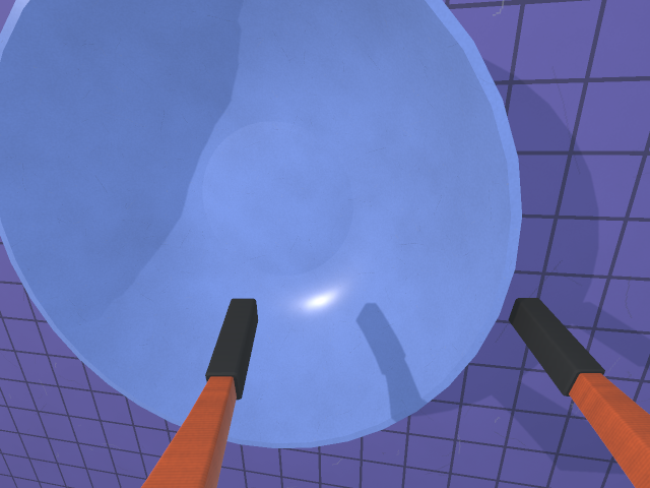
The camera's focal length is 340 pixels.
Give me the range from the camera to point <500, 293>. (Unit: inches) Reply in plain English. The distance between the lens and point <500, 293> is 4 in.
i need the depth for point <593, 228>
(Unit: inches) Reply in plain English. Measured from the camera, point <593, 228> is 6 in away.
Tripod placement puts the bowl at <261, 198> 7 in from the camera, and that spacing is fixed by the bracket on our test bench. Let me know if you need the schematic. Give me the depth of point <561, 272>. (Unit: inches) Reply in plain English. Point <561, 272> has a depth from the camera of 7 in.
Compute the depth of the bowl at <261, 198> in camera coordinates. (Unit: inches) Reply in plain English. The bowl at <261, 198> is at a depth of 7 in.
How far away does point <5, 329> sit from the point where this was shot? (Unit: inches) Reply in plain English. Along the camera's viewing axis, point <5, 329> is 10 in out.
